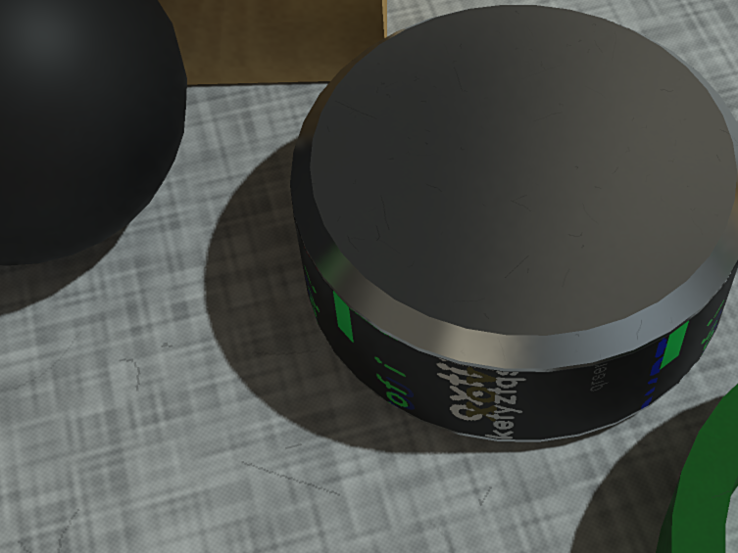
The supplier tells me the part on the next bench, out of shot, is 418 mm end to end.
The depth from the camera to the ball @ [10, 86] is 209 mm.
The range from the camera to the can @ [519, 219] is 215 mm.
